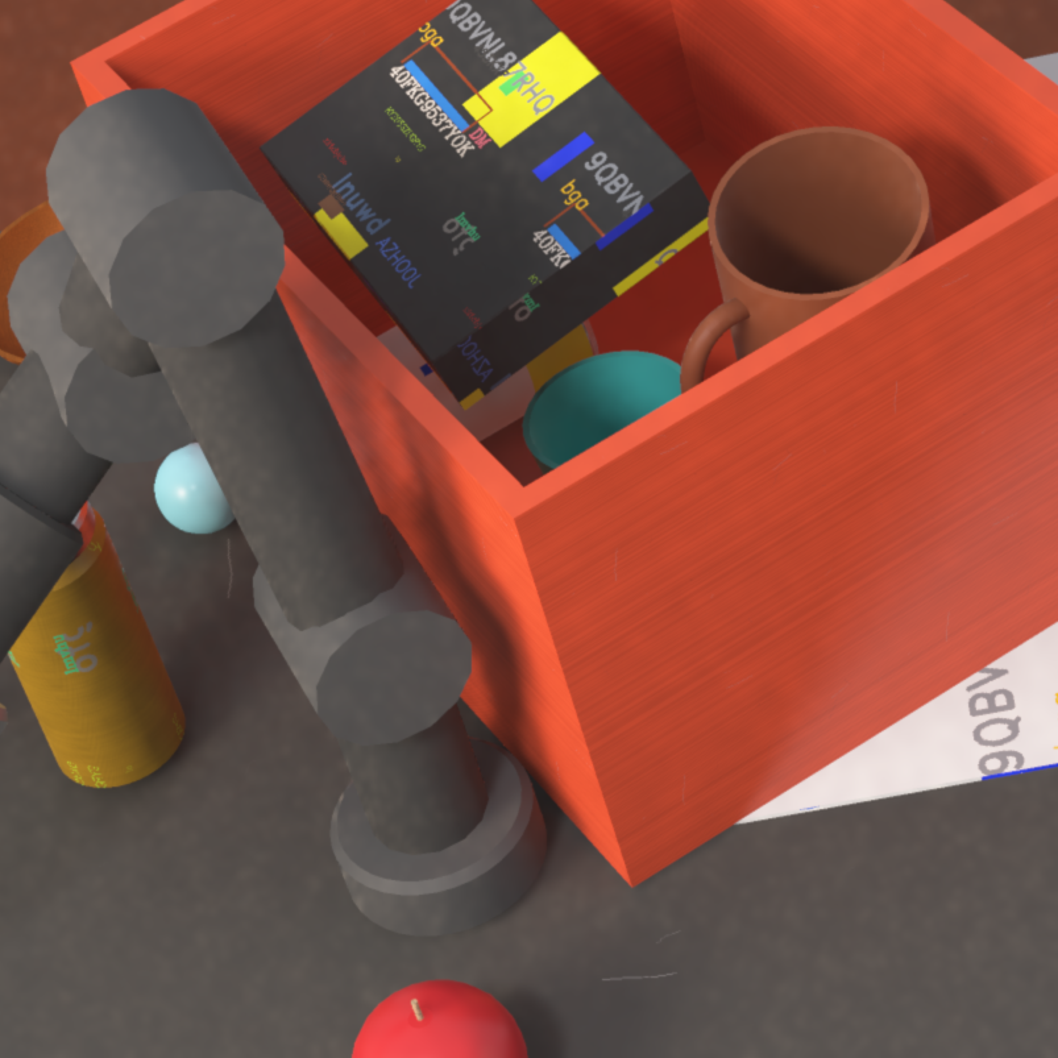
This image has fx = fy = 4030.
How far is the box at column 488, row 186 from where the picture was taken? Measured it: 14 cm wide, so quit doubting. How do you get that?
Real span ≈ 14.0 cm (from the question)
Edges: (360, 280), (614, 90)
Apparent span = √((614 − 360)² + (280 − 90)²) = 317 px
Depth = focal length × real span ÷ apparent span = 4030 × 14.0 ÷ 317 = 178.0 cm
